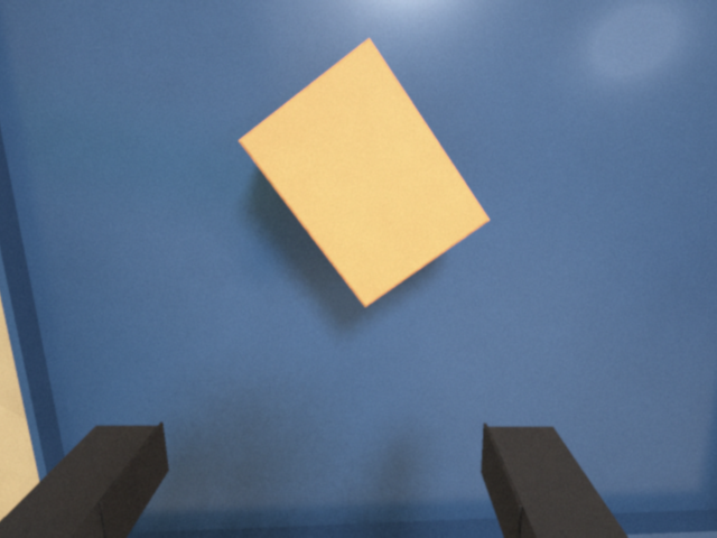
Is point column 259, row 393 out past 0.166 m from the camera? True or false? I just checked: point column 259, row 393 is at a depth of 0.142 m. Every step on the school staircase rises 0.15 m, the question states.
false

